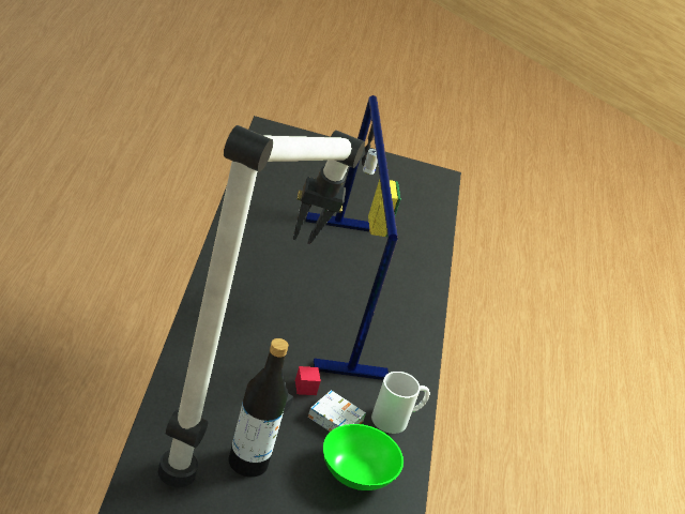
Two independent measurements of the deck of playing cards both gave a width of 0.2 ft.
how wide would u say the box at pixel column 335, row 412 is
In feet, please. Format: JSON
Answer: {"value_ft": 0.3}
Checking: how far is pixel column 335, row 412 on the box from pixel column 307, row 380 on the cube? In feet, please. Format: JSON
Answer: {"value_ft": 0.3}
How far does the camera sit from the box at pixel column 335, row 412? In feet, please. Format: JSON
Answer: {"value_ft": 8.1}
